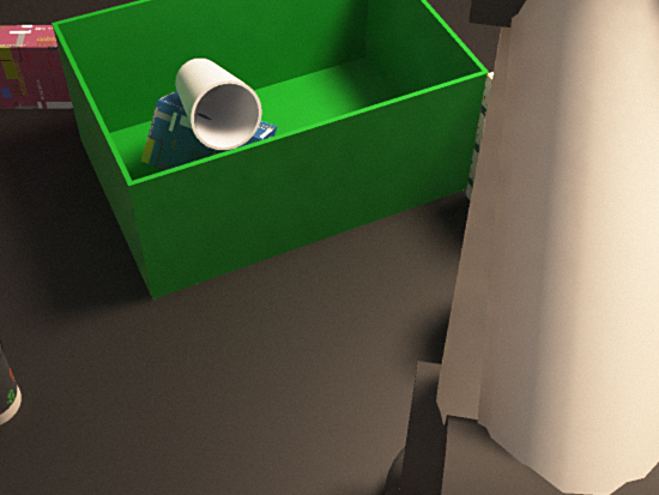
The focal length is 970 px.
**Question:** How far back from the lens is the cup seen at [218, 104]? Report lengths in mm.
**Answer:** 1043

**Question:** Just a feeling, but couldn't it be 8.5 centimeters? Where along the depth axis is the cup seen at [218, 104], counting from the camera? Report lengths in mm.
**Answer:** 1043

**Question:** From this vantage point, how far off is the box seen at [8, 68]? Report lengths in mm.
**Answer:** 1144

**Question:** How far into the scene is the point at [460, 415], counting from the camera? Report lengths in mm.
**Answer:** 688

